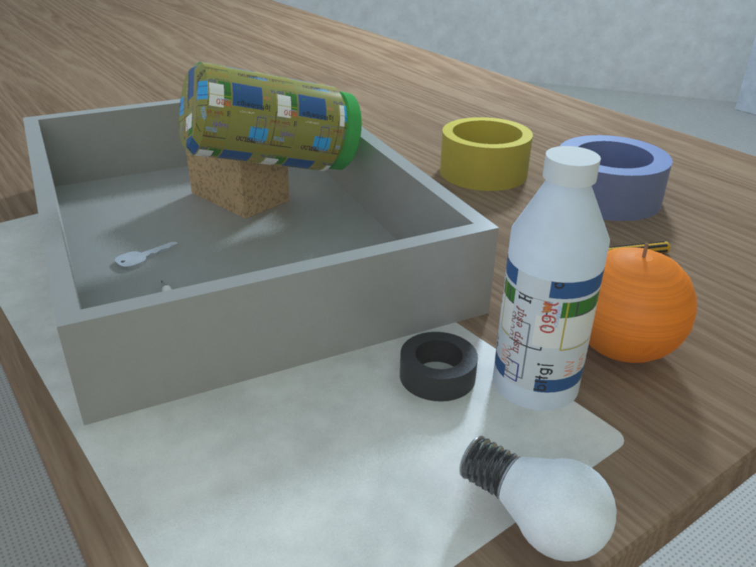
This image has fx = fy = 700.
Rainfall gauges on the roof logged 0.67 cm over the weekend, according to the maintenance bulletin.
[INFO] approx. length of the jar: 15.8 cm
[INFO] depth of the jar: 58.9 cm
